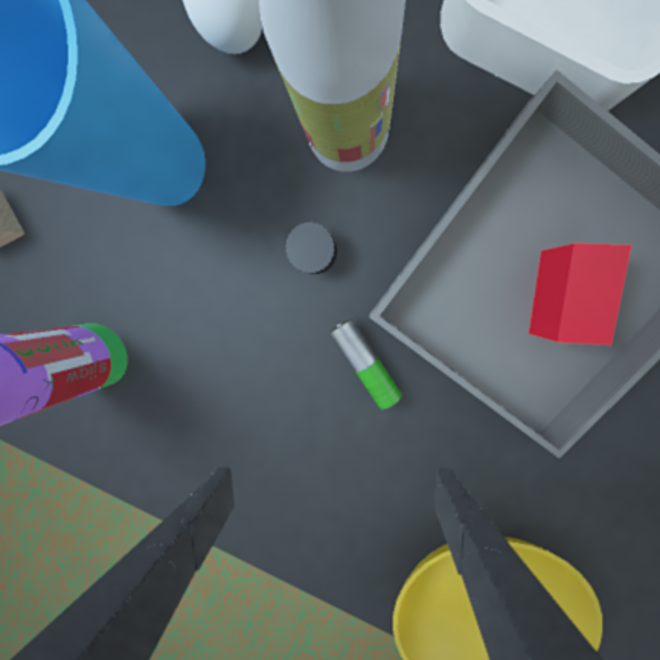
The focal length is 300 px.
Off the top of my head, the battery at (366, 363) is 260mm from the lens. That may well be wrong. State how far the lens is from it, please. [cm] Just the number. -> 20.1
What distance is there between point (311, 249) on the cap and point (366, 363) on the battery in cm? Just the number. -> 8.2
